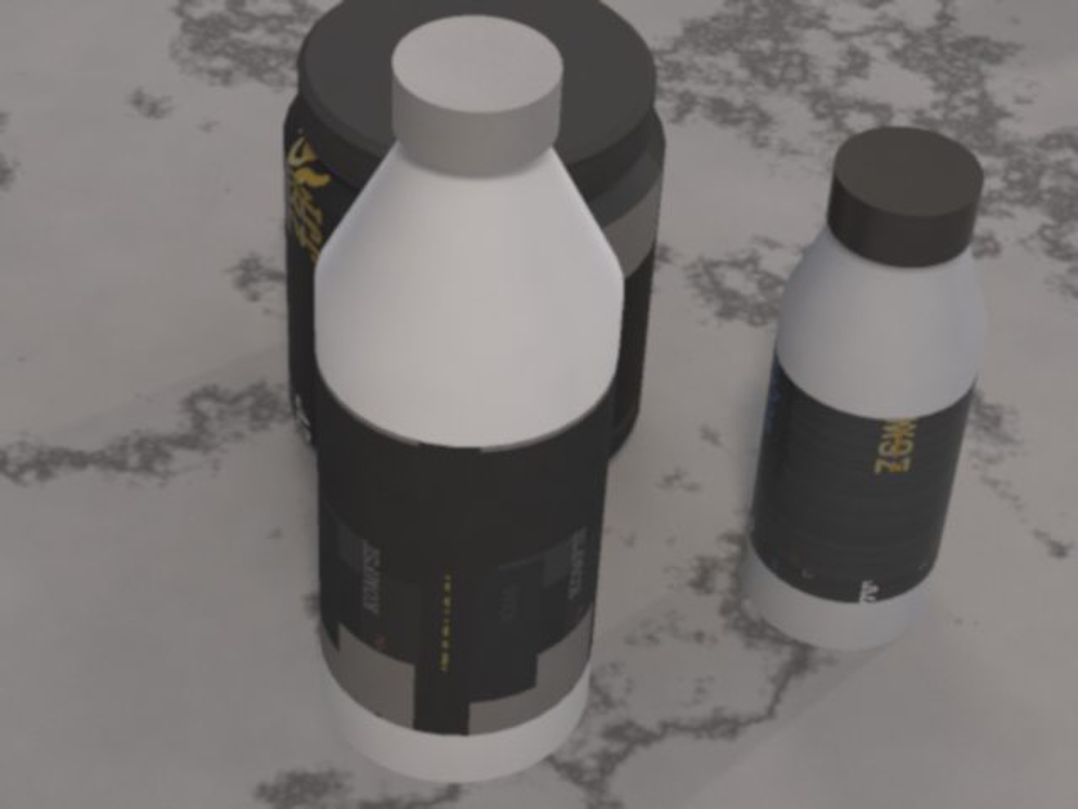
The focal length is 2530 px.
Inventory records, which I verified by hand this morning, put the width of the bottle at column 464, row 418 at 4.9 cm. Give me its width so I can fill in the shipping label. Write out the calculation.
Real size ≈ 4.9 cm (as stated)
So the width is 4.9 cm.
